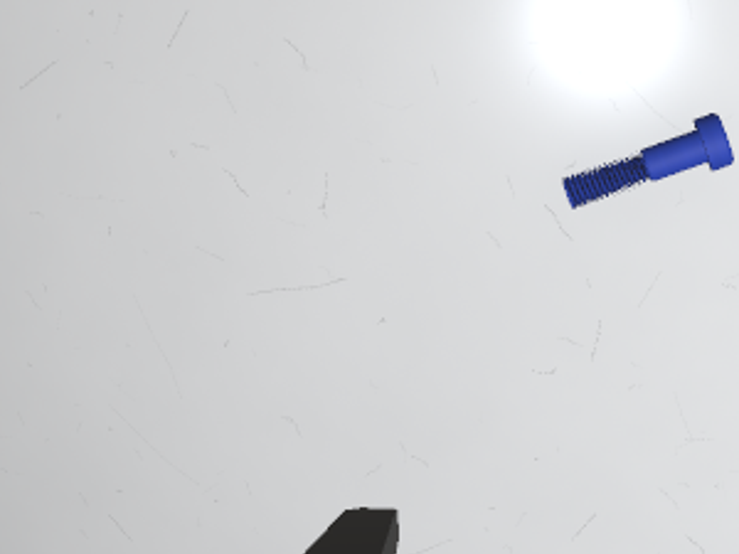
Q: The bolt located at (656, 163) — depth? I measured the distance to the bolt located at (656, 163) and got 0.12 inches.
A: About 11.1 inches, going by the photo. Is 0.12 inches a typo?
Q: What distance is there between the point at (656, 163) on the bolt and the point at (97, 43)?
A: 8.4 inches
